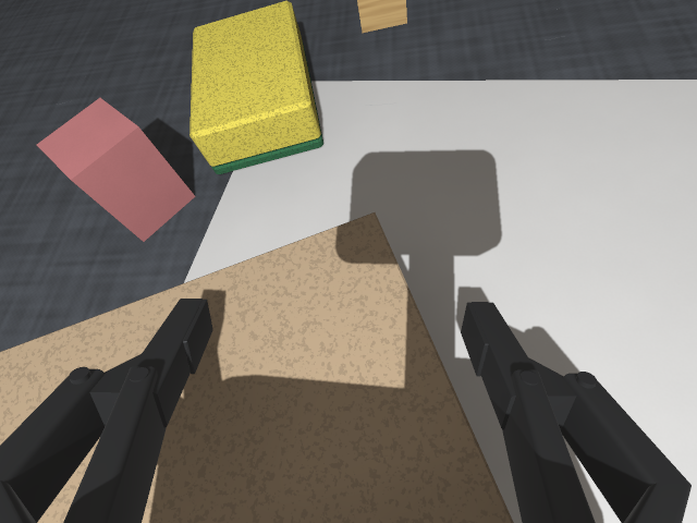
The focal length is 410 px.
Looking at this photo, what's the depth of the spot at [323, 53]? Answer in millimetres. 272 millimetres
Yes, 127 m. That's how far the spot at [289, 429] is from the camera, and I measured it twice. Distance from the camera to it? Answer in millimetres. That 127 m doesn't fit this picture. I'd estimate 127 millimetres.
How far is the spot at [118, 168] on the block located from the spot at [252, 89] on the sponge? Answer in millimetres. 78 millimetres
